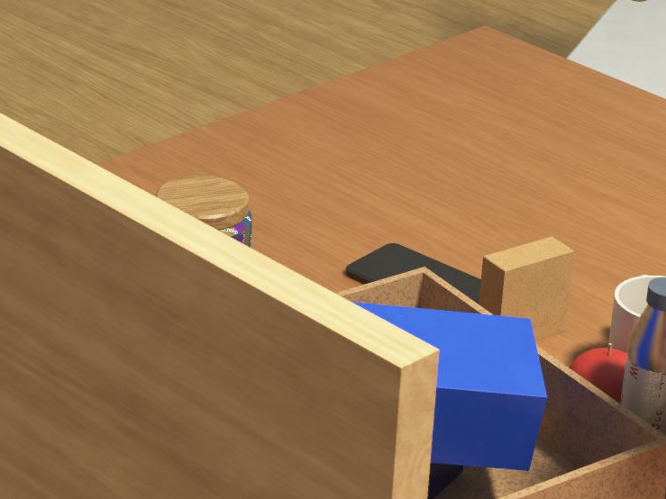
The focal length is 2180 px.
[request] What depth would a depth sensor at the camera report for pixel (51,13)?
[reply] 4.17 m from the camera.
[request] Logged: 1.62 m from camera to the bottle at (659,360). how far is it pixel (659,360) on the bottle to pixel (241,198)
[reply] It comes to 0.39 m.
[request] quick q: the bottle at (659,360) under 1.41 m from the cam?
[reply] No
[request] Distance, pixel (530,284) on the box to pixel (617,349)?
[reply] Straight line: 0.1 m.
